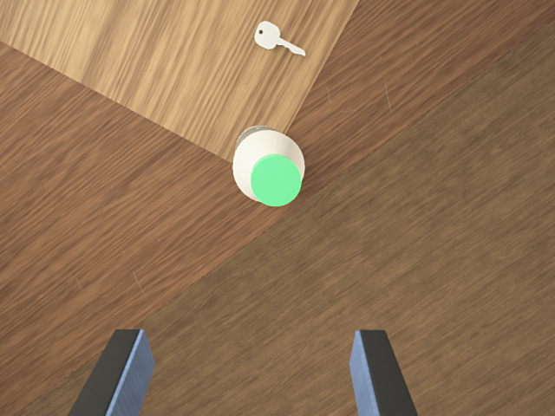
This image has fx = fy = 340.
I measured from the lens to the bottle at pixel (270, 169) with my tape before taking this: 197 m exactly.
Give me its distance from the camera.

That 197 m doesn't fit this picture. I'd estimate 197 millimeters.

